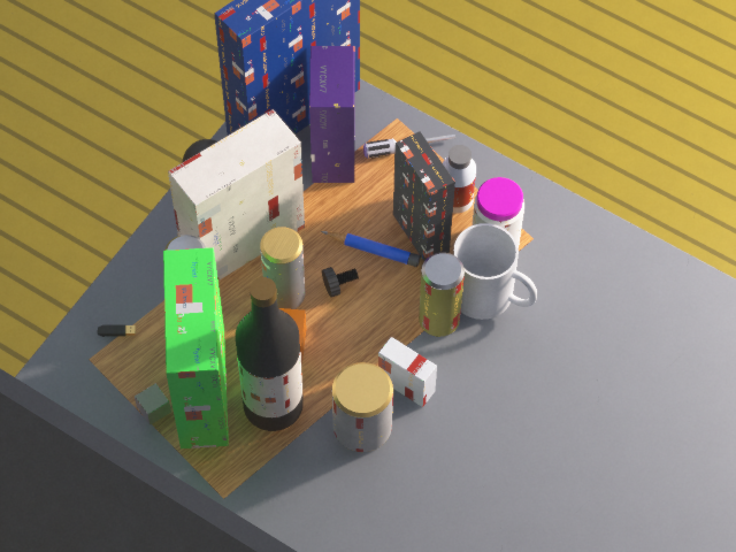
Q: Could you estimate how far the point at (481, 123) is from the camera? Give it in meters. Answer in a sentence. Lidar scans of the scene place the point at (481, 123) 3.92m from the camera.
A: It's 3.92m away.
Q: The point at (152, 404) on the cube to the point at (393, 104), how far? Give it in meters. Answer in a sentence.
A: I get 0.65m.
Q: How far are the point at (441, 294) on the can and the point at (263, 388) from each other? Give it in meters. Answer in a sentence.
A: It comes to 0.29m.
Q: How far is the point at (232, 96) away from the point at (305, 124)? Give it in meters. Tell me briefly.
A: Straight line: 0.18m.
